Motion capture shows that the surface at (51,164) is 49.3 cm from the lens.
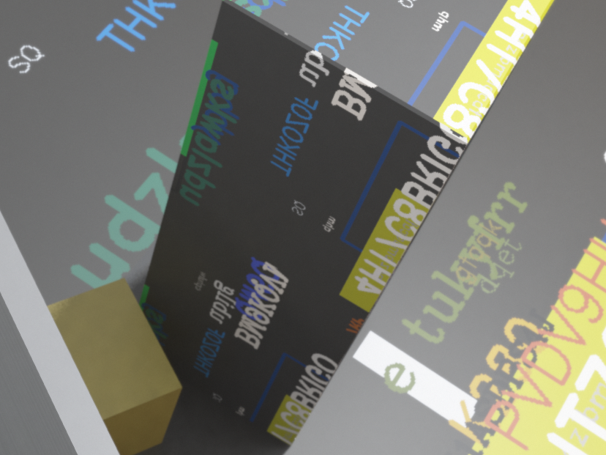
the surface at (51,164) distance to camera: 49.3 cm.
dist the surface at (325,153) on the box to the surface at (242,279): 7.3 cm.
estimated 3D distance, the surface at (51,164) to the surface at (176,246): 10.9 cm.
